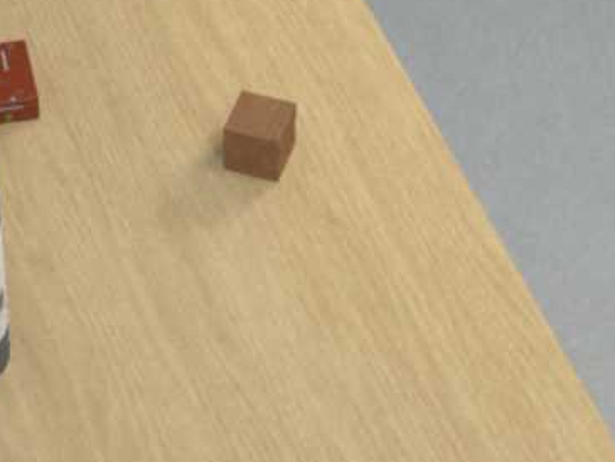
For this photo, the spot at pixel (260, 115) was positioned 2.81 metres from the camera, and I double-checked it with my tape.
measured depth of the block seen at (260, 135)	2.79 metres
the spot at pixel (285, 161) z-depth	2.84 metres
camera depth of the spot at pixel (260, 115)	2.81 metres
